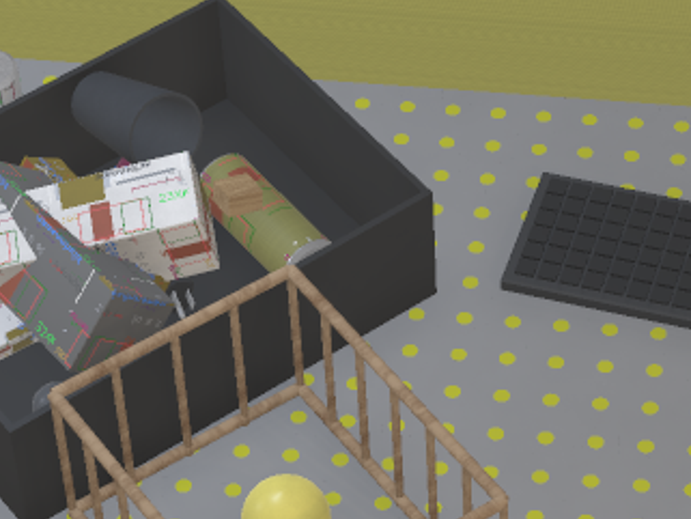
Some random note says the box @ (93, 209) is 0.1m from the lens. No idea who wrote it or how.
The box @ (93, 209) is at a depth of 2.6m.
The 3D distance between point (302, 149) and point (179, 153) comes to 0.2m.
